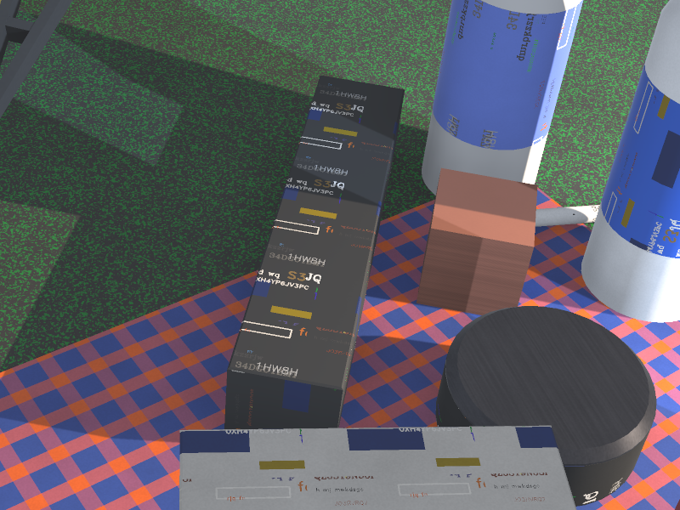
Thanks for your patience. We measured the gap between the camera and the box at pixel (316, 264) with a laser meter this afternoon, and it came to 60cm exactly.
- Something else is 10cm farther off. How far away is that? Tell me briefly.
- That would be 70cm.
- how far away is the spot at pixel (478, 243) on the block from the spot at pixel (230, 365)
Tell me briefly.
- 16cm
